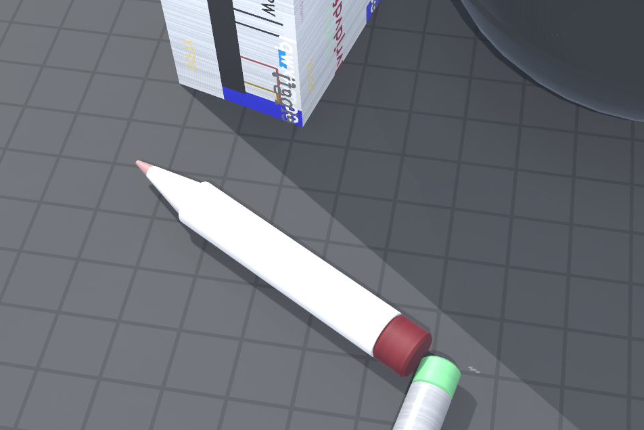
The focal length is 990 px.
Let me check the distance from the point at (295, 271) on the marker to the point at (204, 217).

~4.2 centimetres.

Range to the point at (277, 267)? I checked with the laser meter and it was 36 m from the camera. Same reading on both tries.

That 36 m doesn't fit this picture. I'd estimate 35.8 centimetres.

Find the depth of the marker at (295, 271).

~35.6 centimetres.

